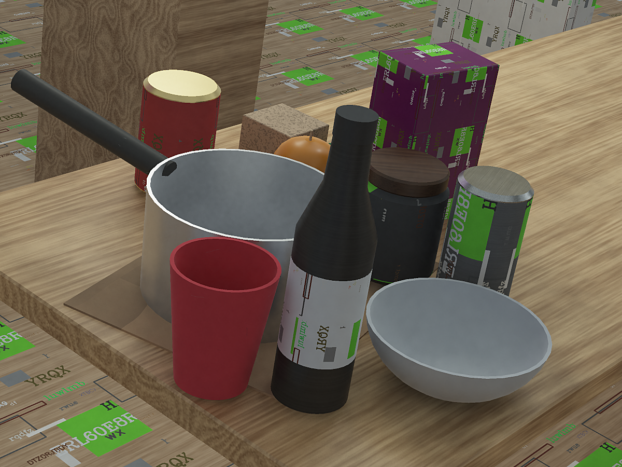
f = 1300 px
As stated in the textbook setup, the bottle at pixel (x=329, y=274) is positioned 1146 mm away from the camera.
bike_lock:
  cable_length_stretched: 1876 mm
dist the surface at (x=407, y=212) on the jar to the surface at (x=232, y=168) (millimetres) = 199
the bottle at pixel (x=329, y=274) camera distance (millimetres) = 1146
